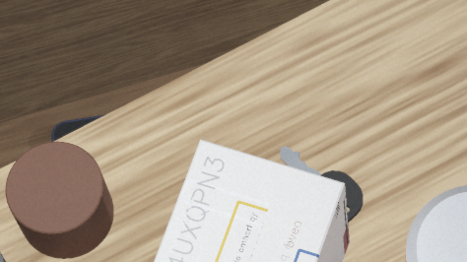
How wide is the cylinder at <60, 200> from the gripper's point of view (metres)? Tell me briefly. For the cylinder at <60, 200>, the width is 0.041 meters.
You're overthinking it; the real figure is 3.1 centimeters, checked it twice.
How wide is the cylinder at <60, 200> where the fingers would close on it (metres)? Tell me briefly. Measured across, the cylinder at <60, 200> comes to 0.031 meters.
